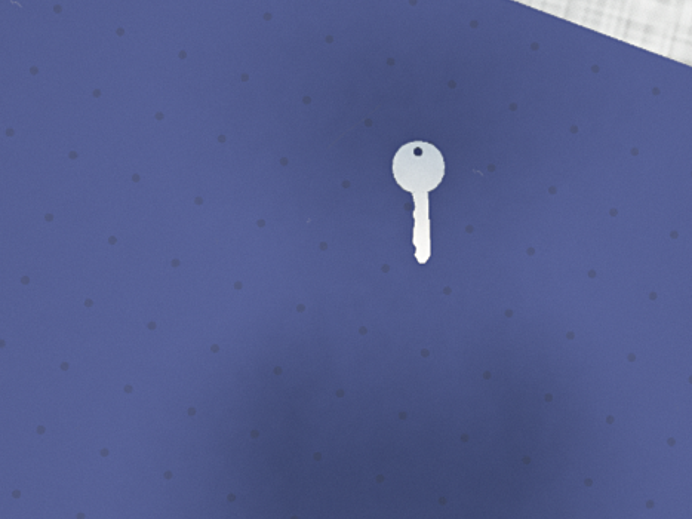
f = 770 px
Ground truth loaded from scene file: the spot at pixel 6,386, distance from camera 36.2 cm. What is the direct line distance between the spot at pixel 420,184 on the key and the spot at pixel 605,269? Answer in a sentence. Going straight from the spot at pixel 420,184 on the key to the spot at pixel 605,269 covers 9.5 cm.
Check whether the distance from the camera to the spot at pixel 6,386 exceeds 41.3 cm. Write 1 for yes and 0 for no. 0
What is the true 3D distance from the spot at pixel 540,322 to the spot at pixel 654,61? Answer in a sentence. Measured in 3D, the distance from the spot at pixel 540,322 to the spot at pixel 654,61 is 13.5 cm.
